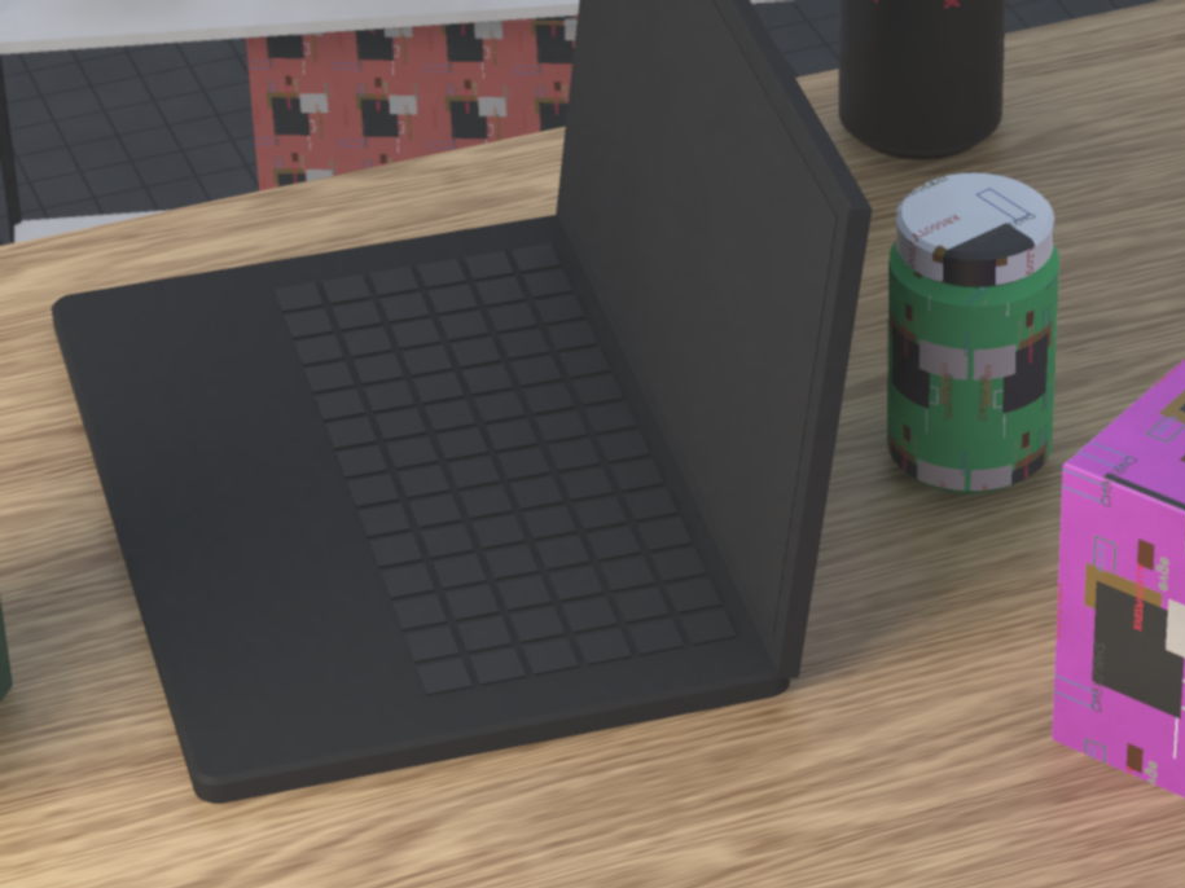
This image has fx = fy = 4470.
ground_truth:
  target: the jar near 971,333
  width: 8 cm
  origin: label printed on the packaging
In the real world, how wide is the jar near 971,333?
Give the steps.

True size = 8.0 cm (from the question)
There's nothing to calculate: the width is 8.0 cm.
